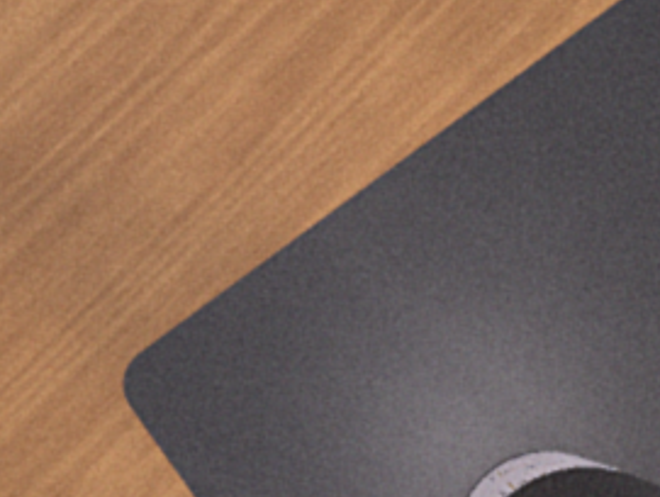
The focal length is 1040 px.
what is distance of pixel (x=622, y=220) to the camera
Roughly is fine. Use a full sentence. Relative to the camera, pixel (x=622, y=220) sits at a depth of 16 in.
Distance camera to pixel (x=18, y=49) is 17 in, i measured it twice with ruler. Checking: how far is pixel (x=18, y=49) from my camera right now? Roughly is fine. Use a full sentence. The distance from the camera to pixel (x=18, y=49) is 17 in.
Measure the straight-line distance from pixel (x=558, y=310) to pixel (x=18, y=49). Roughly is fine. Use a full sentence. The direct distance between pixel (x=558, y=310) and pixel (x=18, y=49) works out to 9 in.
